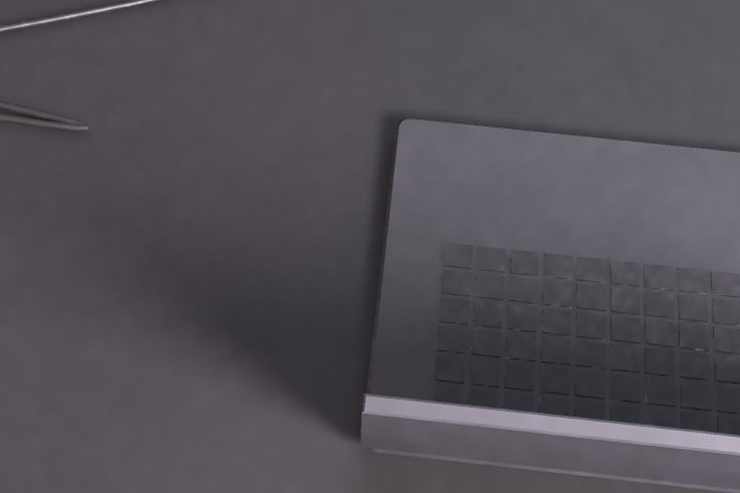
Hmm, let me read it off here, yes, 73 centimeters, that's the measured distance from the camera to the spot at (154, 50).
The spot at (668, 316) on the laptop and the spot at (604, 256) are 3.8 centimeters apart.
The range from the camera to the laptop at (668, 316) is 64.6 centimeters.
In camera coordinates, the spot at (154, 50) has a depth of 73 centimeters.
